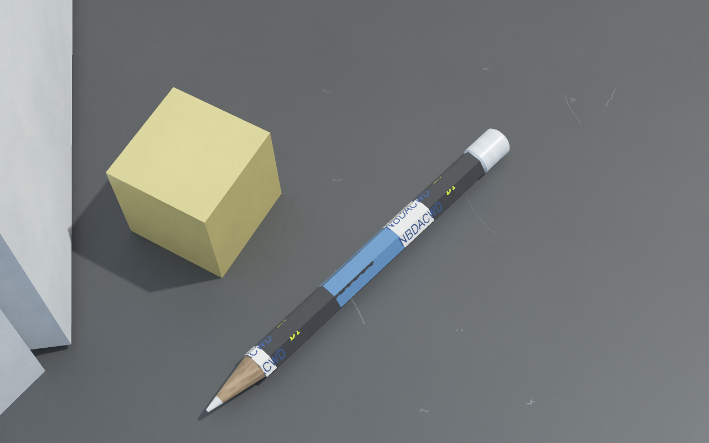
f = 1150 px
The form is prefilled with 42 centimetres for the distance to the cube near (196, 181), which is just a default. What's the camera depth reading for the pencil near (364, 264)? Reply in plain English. The distance from the camera to the pencil near (364, 264) is 37.7 centimetres.
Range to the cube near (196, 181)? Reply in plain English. The cube near (196, 181) is at a depth of 36.3 centimetres.
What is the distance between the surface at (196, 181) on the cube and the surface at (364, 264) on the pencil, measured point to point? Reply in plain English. The direct distance between the surface at (196, 181) on the cube and the surface at (364, 264) on the pencil works out to 6.1 centimetres.
